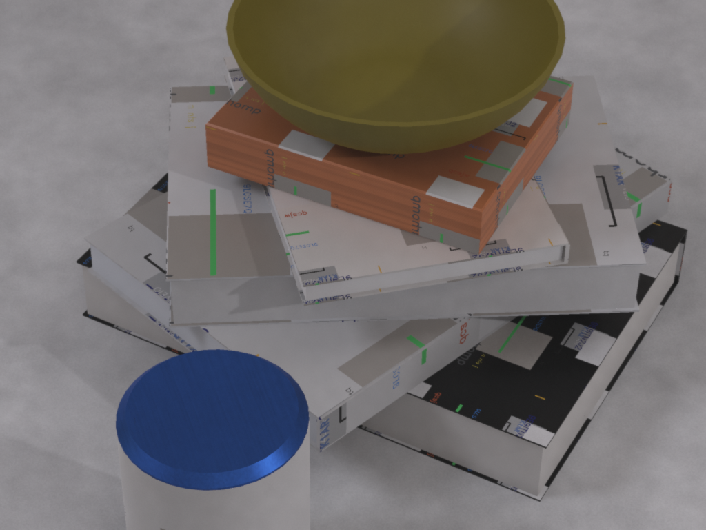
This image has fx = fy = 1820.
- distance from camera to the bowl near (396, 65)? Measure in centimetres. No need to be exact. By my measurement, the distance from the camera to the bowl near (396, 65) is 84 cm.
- 84 cm
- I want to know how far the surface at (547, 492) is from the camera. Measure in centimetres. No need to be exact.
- 81 cm
